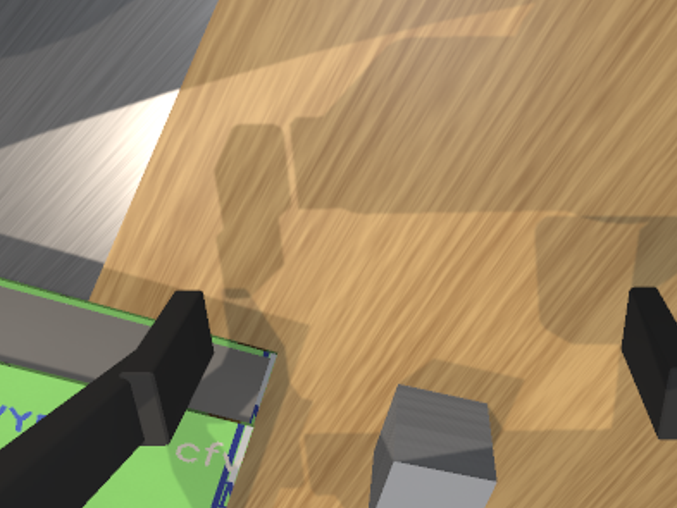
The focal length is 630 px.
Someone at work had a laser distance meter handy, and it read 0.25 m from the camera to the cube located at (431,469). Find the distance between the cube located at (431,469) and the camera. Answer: 0.25 m.
